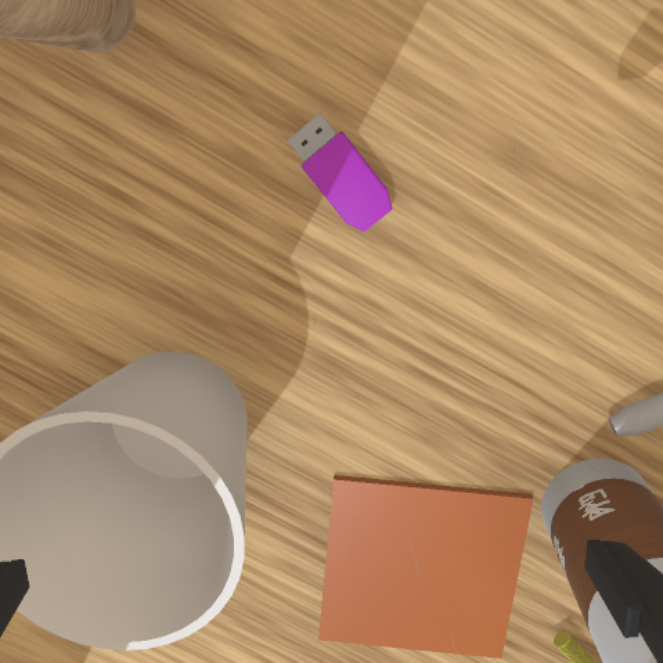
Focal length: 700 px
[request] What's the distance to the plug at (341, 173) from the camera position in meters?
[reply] The z-distance from the camera to the plug at (341, 173) is 0.232 metres.
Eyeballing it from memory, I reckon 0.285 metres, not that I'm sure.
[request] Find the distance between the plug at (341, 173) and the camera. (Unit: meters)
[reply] Measured from the camera, the plug at (341, 173) is 0.232 metres away.
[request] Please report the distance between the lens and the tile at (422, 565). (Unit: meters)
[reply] Along the camera's viewing axis, the tile at (422, 565) is 0.285 metres out.
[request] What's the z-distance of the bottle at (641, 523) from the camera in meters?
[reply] The bottle at (641, 523) is at a depth of 0.229 metres.
